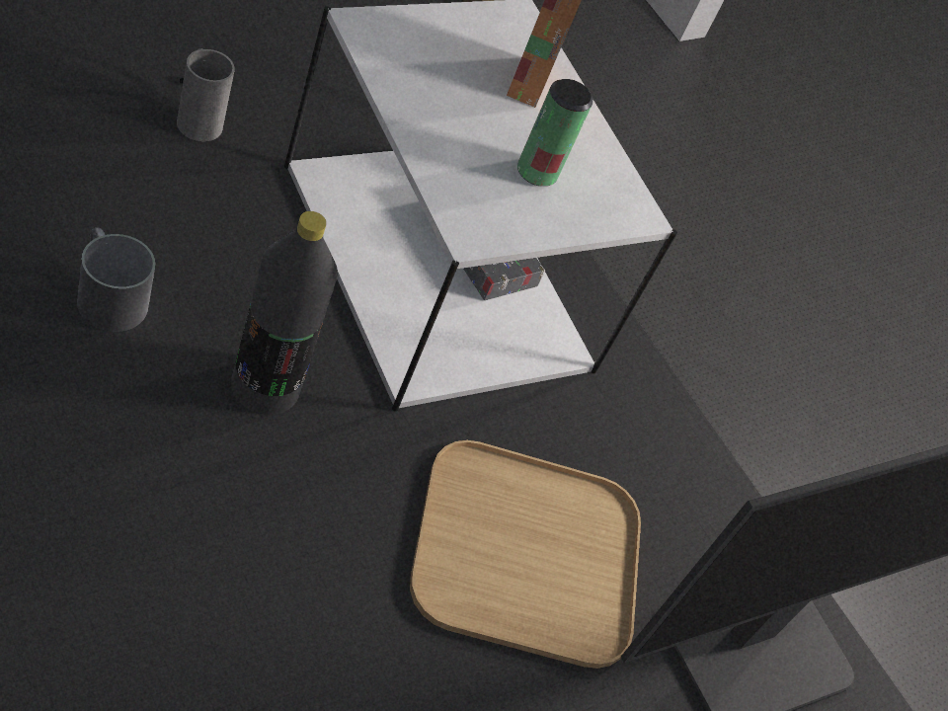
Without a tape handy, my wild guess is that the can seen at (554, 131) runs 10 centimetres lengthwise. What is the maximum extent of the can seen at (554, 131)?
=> Approx. 14 centimetres
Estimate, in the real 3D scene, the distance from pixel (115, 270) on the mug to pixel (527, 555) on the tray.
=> Approx. 64 centimetres
